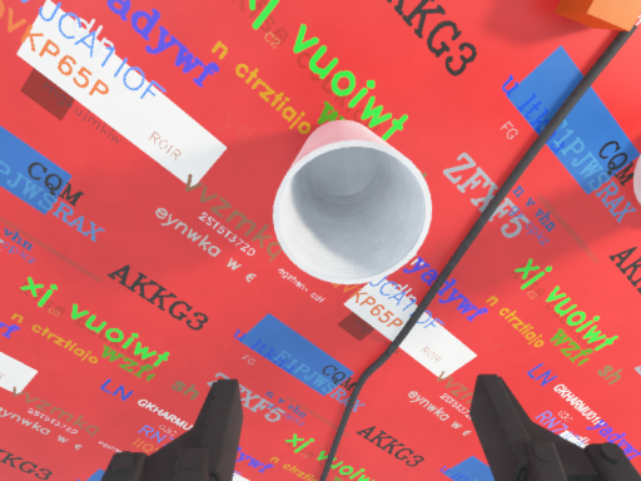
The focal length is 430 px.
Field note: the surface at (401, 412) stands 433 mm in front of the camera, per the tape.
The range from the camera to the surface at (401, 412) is 433 mm.
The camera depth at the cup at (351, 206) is 302 mm.
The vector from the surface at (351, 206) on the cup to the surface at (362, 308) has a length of 108 mm.
